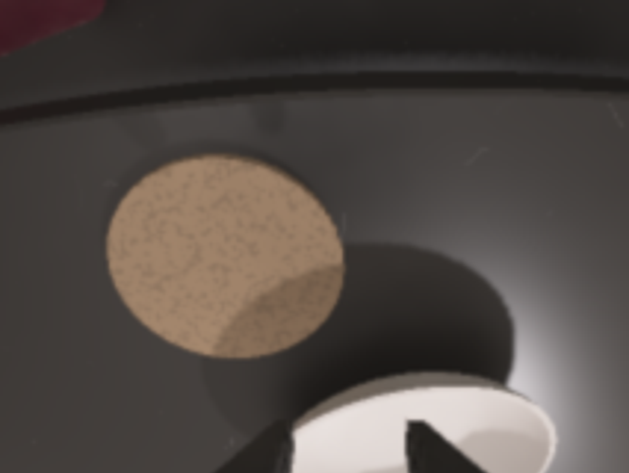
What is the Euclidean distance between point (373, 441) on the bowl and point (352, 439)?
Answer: 1.1 cm
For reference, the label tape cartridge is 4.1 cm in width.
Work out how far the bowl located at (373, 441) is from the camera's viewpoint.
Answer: 24 cm
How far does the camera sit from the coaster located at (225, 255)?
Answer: 17.9 cm
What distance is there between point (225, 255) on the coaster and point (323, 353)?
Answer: 6.4 cm
